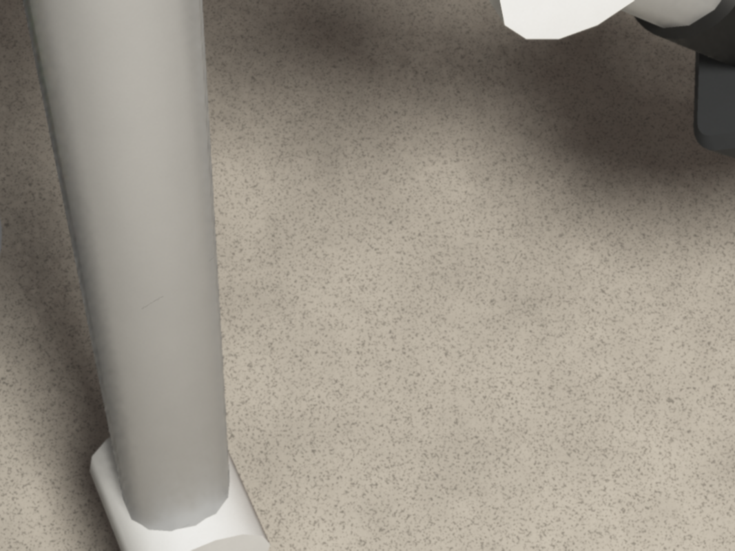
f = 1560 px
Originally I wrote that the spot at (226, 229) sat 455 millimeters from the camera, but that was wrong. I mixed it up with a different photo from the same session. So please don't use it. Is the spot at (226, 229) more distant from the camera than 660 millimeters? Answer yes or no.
Yes.

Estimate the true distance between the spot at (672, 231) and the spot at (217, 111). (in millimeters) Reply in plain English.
Approximately 279 millimeters.

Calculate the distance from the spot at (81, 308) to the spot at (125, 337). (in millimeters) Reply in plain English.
That's roughly 409 millimeters.

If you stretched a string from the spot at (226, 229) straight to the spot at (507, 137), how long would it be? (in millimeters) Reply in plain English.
Approximately 178 millimeters.

